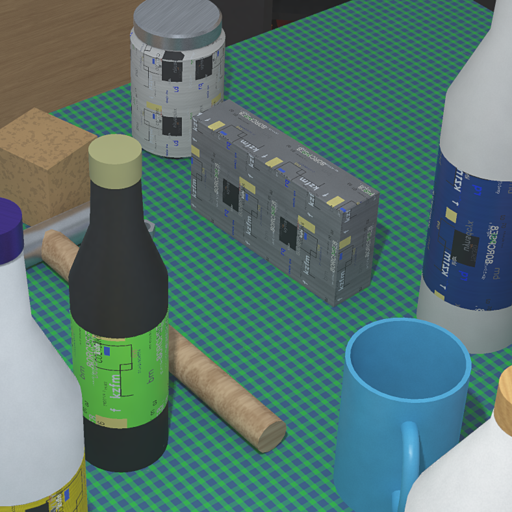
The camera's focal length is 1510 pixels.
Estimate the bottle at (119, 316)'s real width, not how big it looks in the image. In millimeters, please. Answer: 58
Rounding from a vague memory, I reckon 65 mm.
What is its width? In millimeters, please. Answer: 58
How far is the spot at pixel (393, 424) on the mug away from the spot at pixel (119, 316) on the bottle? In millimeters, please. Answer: 173
